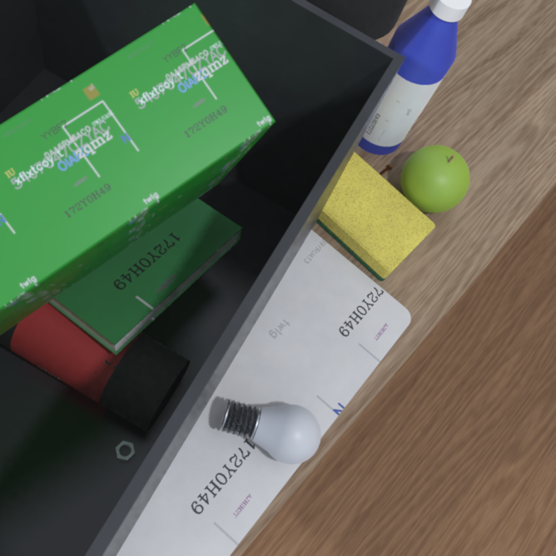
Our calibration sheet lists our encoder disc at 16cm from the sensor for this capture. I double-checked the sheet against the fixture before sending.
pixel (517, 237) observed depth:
149.5cm
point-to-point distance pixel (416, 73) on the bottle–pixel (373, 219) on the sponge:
13.2cm
